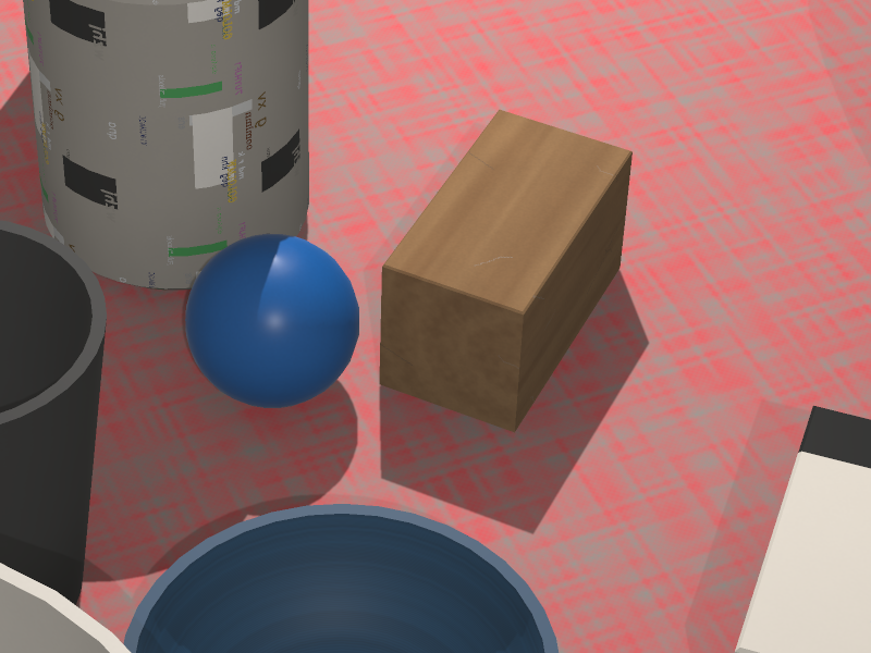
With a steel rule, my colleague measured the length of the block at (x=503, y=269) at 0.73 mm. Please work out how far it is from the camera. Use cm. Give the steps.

0.73 mm can't be right, so I'll go by the picture.
Physical size ~ 8.0 cm
Opposite edges: (417, 398), (584, 136)
Size in the image = sqrt((584 - 417)**2 + (398 - 136)**2) = 311 px
Focal length ~ 2570 px
Depth = focal length * physical size / size in the image = 2570 * 8.0 / 311 = 66.1 cm
